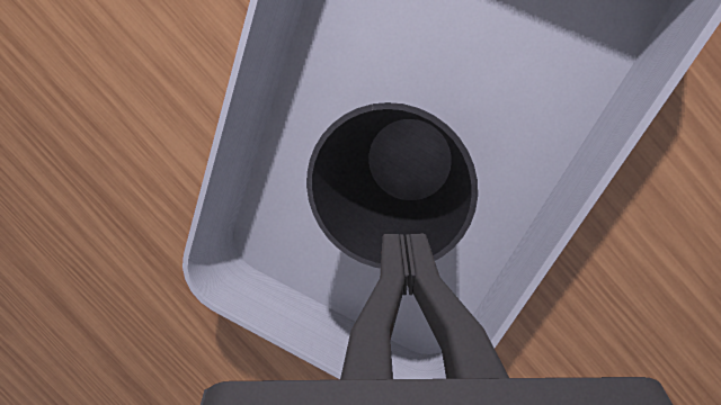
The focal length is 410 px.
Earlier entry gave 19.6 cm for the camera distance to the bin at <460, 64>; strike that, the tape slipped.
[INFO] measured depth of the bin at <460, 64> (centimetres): 25.2
